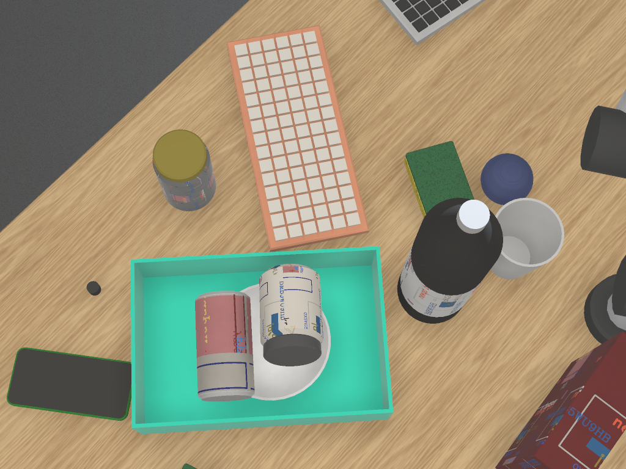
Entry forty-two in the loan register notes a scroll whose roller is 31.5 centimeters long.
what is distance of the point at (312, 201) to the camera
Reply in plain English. 125.9 centimeters.
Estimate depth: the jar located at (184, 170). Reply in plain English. 115.6 centimeters from the camera.
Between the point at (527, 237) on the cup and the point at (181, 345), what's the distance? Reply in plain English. It comes to 45.8 centimeters.
